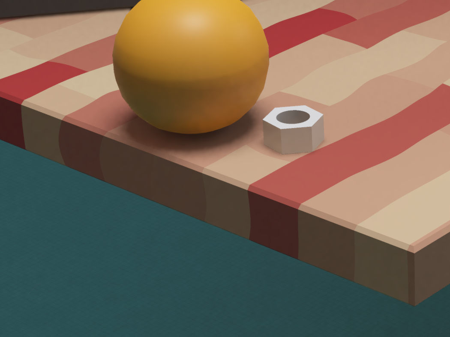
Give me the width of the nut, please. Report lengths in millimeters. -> 29 millimetres
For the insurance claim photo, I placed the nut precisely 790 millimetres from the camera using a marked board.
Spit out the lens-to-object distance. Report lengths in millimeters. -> 790 millimetres
